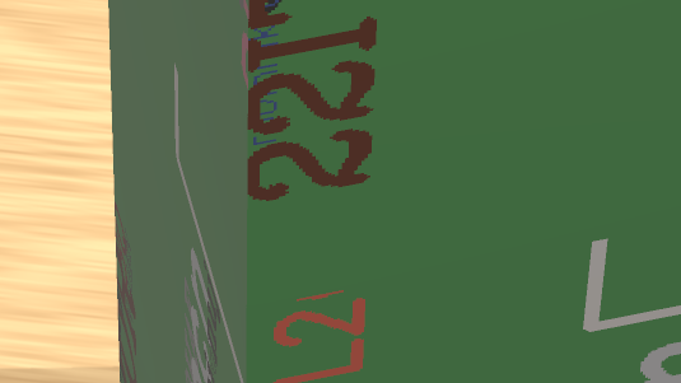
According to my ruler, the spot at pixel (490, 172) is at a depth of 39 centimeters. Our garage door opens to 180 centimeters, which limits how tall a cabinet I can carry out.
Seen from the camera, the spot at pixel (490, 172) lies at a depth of 39 centimeters.
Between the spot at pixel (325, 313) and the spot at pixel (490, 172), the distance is 2 centimeters.
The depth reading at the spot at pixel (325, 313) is 40 centimeters.
